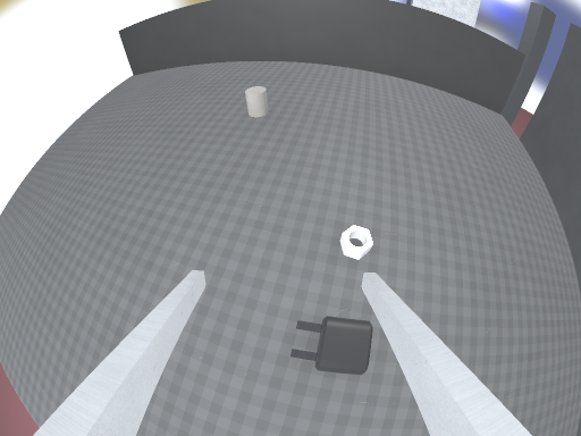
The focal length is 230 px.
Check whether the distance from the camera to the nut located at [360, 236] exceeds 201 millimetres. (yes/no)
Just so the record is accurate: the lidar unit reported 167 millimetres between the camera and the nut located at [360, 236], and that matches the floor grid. No.
